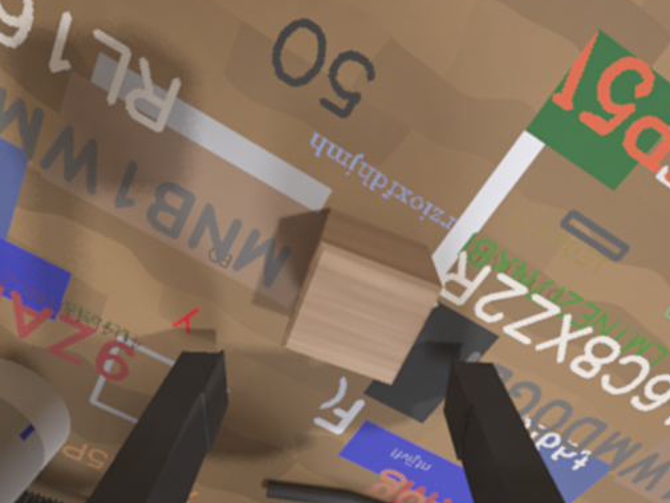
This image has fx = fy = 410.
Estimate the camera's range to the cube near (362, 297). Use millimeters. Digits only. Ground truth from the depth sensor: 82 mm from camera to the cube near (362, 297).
82
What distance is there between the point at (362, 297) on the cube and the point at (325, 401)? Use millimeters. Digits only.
57
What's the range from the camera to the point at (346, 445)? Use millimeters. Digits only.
131
